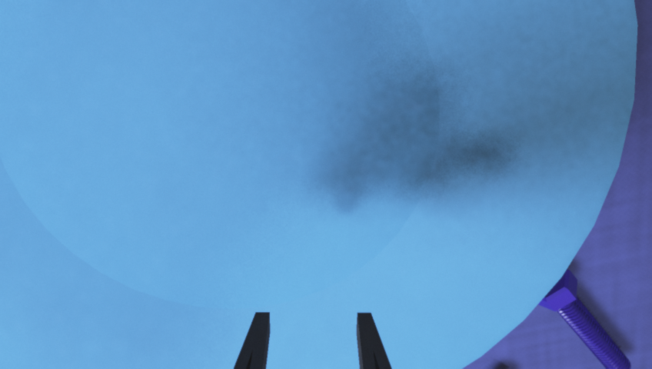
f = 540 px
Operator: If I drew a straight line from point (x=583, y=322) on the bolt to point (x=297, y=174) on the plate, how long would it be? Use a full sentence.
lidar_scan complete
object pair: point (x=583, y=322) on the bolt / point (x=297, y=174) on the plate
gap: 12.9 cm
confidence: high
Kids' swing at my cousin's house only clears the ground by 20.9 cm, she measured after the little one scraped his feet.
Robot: The 3D distance between point (x=583, y=322) on the bolt and point (x=297, y=174) on the plate comes to 12.9 cm.
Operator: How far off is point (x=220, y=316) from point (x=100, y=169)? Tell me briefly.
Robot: Straight-line distance, point (x=100, y=169) to point (x=220, y=316): 7.4 cm.
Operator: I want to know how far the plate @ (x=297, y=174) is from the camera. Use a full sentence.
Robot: The camera sees the plate @ (x=297, y=174) at a depth of 18.7 cm.
